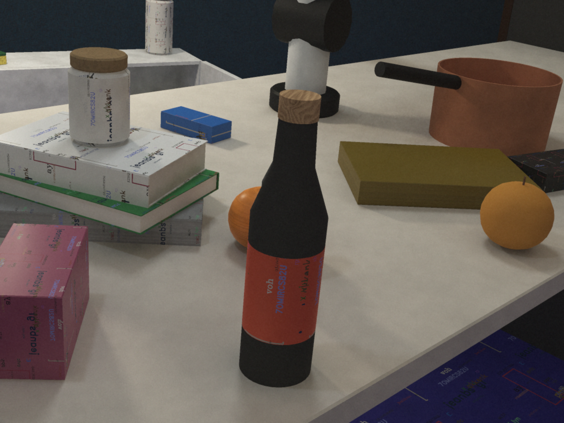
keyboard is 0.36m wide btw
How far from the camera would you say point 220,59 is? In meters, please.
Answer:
3.988 metres.
